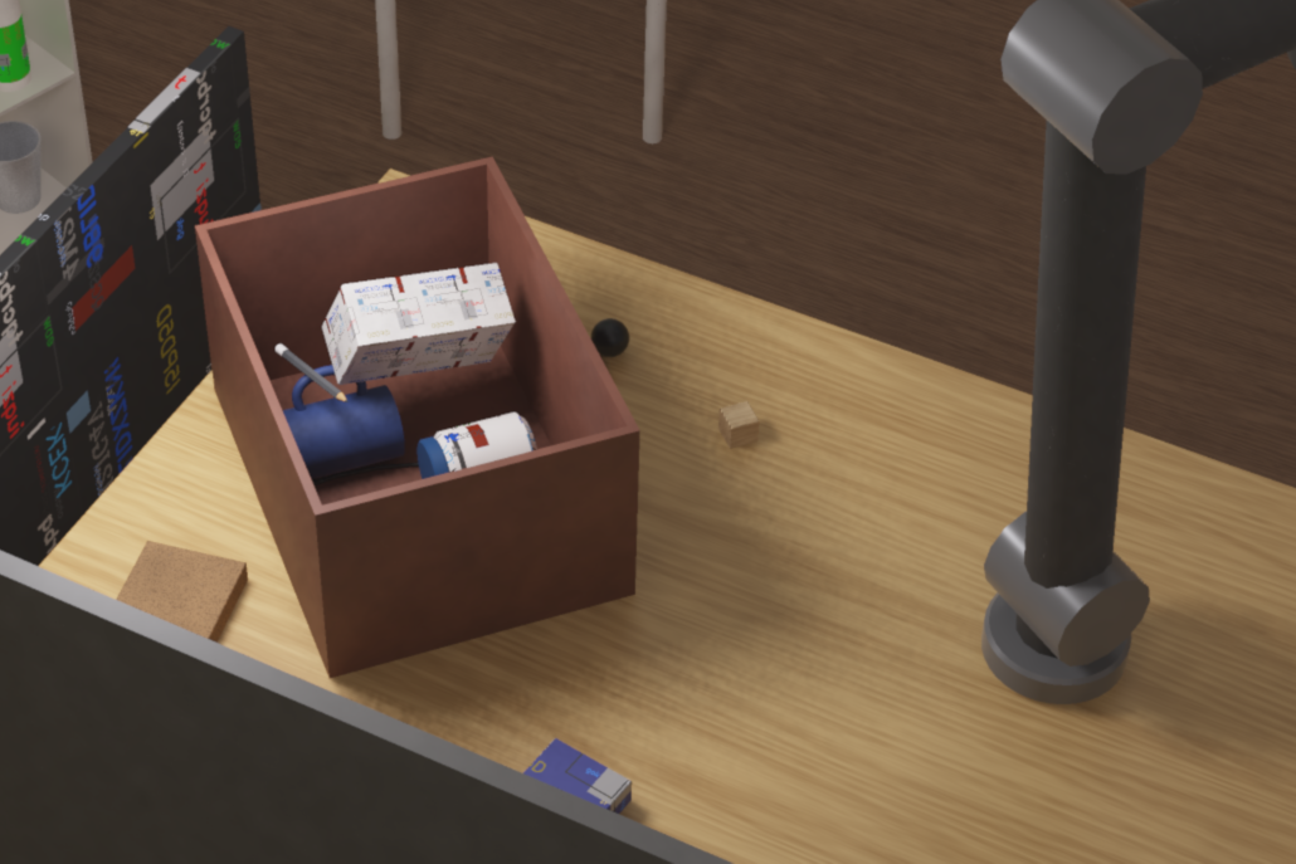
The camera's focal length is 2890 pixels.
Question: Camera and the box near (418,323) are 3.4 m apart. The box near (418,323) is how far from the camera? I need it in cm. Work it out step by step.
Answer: Distance from the camera = 340.0 cm (your figure)
So the depth is 340.0 cm.
